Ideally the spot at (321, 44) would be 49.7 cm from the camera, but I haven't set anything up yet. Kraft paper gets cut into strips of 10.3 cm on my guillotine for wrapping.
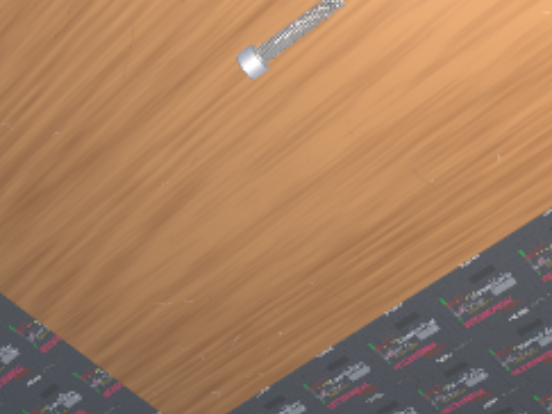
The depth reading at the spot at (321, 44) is 38.8 cm.
